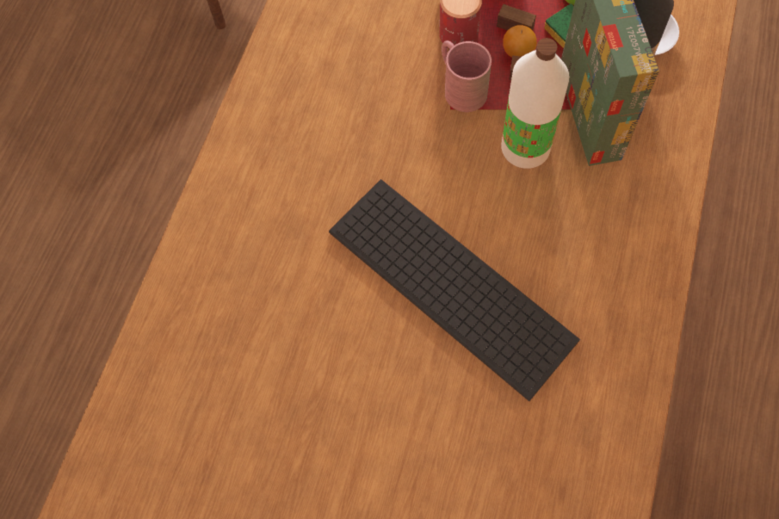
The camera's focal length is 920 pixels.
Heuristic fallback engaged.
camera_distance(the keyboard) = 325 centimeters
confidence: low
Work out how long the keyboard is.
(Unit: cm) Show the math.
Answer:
Distance from the camera ≈ 151.1 cm
Opposite edges: (355, 204), (555, 370)
Size in pixels = √((555 − 355)² + (370 − 204)²) = 260 px
True size = distance from the camera × size in pixels ÷ focal length = 151.1 × 260 ÷ 920 = 42.7 cm
